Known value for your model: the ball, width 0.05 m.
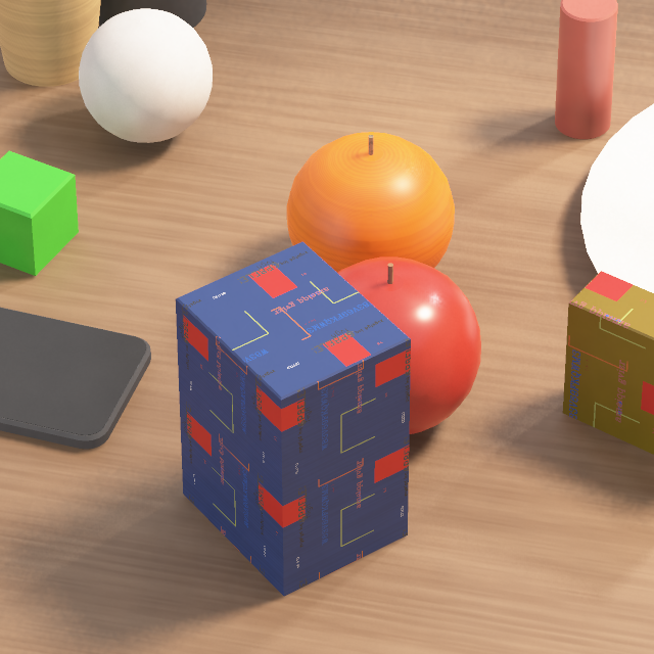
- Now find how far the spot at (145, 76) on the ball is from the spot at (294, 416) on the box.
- 0.24 m
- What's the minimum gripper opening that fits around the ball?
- 0.05 m
